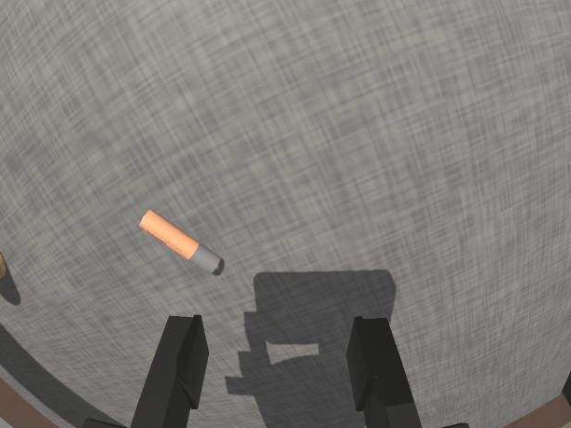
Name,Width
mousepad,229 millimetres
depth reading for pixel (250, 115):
131 millimetres
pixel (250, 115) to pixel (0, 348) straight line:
359 millimetres
